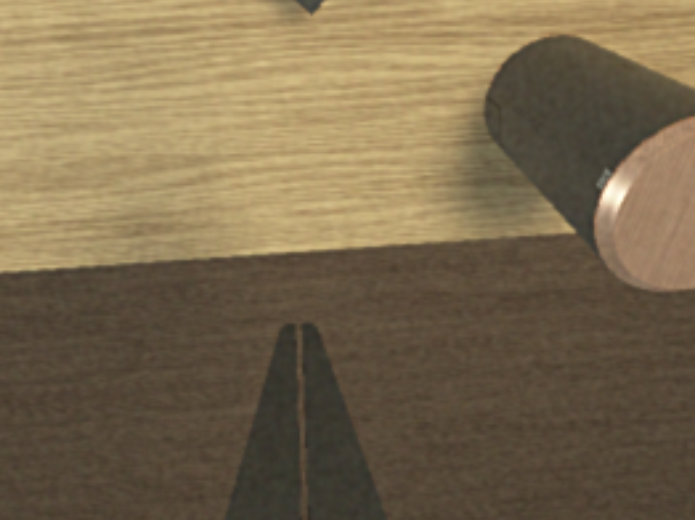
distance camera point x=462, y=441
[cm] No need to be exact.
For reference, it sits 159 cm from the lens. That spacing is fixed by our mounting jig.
159 cm
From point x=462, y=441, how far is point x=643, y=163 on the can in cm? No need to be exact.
149 cm
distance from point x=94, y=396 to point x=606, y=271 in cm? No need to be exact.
118 cm
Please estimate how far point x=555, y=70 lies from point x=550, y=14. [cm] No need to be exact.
5 cm
